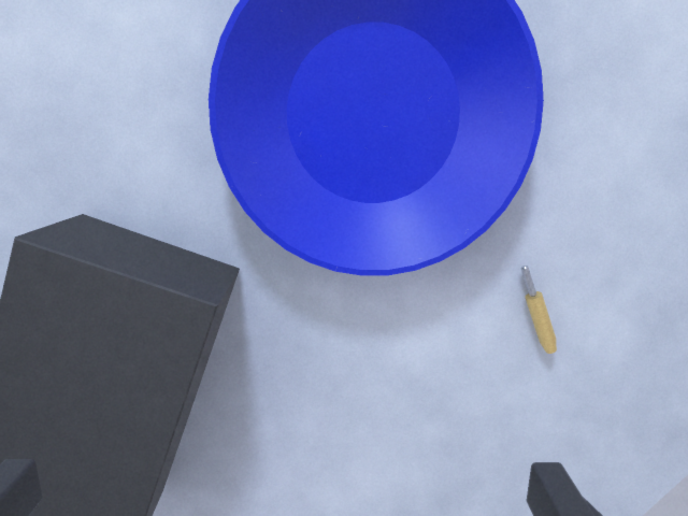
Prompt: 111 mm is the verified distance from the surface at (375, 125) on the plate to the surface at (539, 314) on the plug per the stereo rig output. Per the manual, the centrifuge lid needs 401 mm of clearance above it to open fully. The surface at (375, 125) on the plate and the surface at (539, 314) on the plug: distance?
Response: 111 mm

